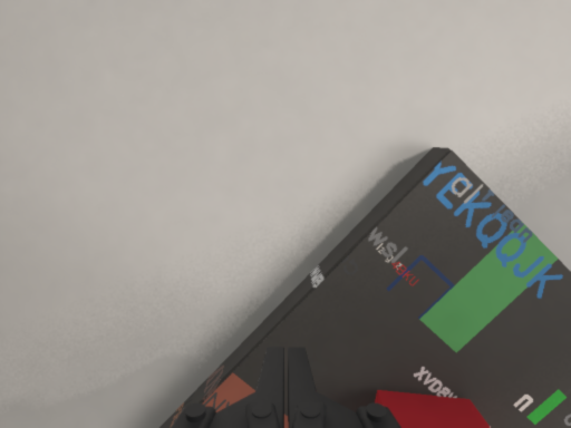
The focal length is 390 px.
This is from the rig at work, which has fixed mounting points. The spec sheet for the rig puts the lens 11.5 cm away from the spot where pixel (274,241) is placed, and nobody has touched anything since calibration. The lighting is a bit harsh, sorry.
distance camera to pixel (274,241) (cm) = 11.5
